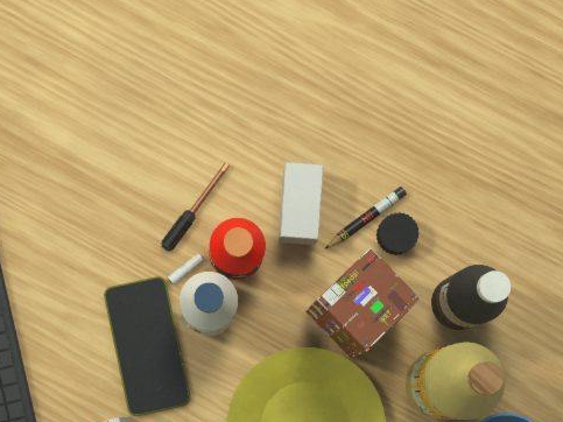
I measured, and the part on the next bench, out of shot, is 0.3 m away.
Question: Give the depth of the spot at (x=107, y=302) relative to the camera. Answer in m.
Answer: 1.78

